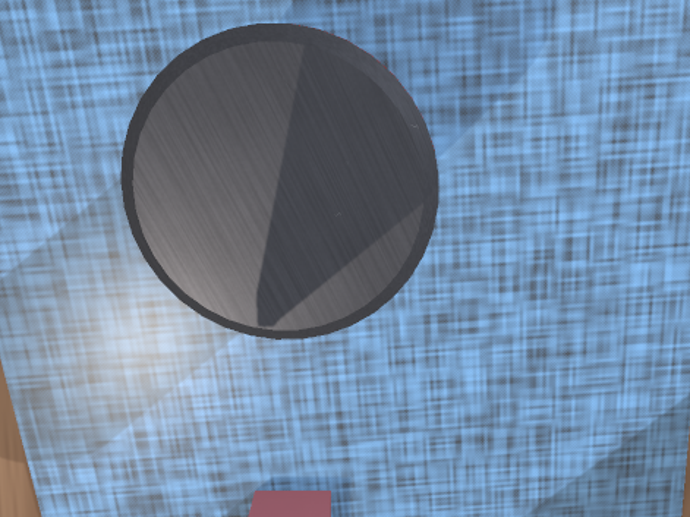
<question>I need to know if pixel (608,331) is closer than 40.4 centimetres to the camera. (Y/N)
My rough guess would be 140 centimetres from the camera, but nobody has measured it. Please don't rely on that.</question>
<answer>Y</answer>
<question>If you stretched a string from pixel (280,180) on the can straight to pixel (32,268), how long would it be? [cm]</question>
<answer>16.6</answer>
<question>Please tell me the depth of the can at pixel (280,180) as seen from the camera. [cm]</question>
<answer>15.1</answer>
